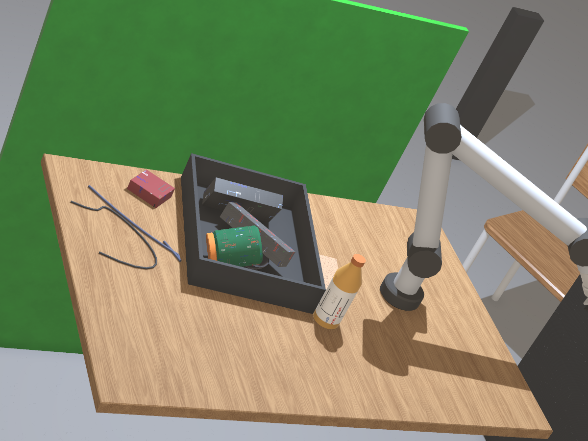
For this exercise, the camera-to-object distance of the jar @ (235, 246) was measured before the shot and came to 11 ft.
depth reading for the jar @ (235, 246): 11 ft
